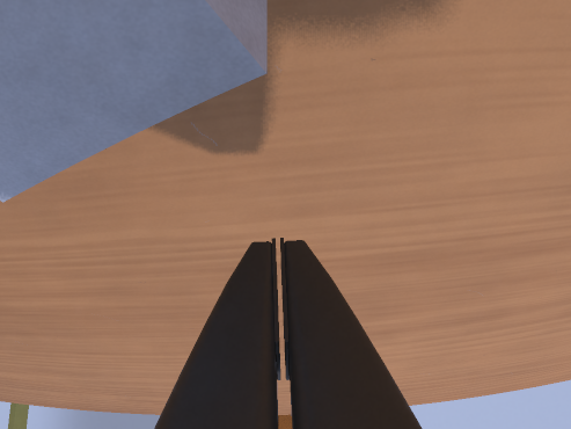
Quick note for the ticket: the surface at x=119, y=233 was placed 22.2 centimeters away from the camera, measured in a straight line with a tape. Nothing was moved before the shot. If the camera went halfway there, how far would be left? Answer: 11.1 centimeters
